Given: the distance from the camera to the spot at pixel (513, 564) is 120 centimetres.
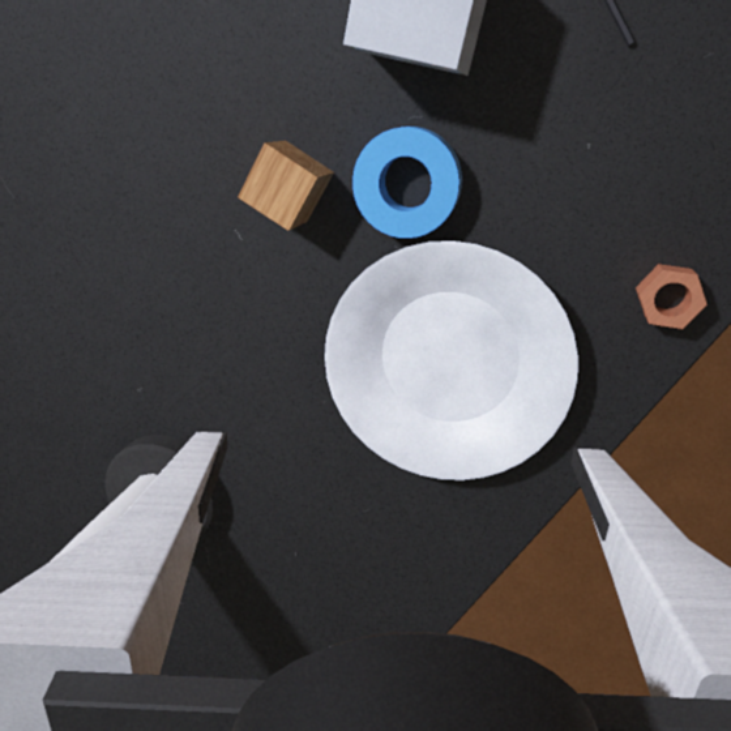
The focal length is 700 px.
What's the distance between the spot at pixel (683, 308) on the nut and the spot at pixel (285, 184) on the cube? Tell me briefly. Straight line: 19.1 centimetres.
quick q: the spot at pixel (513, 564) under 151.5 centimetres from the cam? yes
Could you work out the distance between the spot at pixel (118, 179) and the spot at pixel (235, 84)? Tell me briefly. Straight line: 8.4 centimetres.
